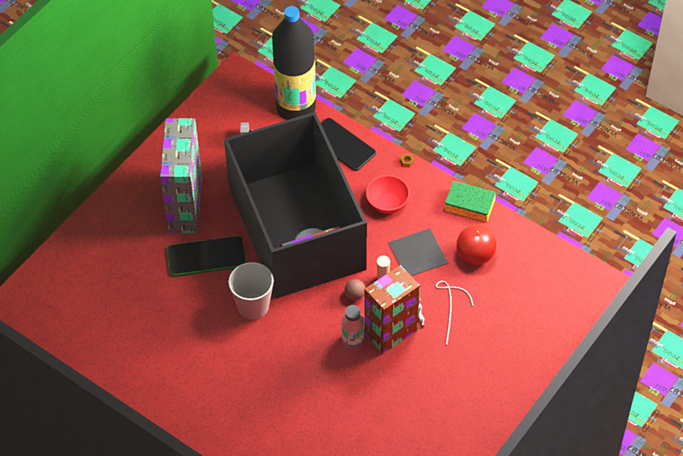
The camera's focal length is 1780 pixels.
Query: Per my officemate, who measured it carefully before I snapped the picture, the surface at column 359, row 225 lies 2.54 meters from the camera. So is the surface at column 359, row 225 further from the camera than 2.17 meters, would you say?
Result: yes
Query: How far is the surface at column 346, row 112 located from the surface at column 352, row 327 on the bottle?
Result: 1.04 meters
